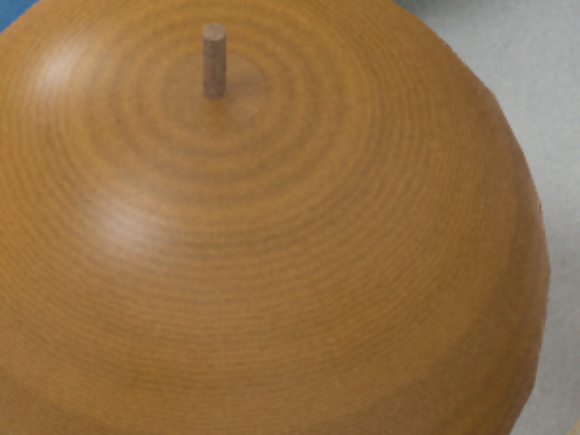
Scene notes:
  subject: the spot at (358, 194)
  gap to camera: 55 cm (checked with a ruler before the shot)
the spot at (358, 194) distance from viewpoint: 55 cm.
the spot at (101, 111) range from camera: 55 cm.
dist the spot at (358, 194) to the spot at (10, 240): 5 cm.
